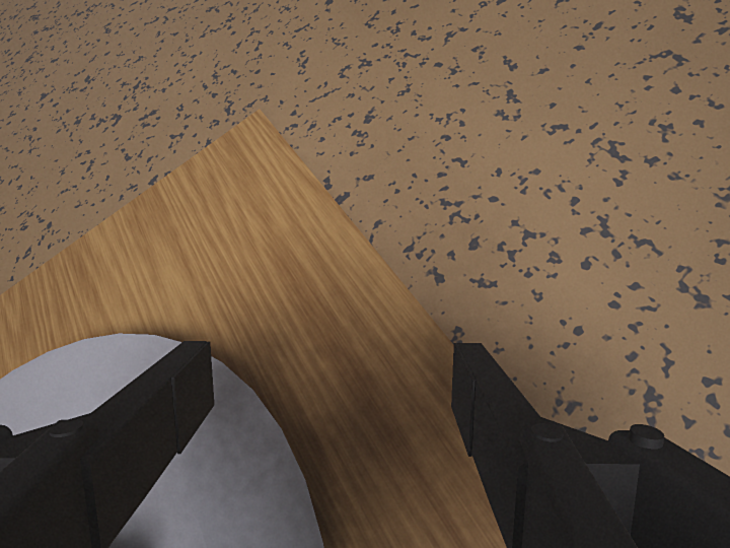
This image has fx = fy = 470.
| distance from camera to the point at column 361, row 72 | 24.4 centimeters. |
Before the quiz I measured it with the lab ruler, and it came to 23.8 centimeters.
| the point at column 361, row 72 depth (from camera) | 23.8 centimeters. |
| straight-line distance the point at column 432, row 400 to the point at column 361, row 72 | 16.8 centimeters. |
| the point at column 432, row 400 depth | 15.1 centimeters. |
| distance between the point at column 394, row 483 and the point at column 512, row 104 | 15.5 centimeters. |
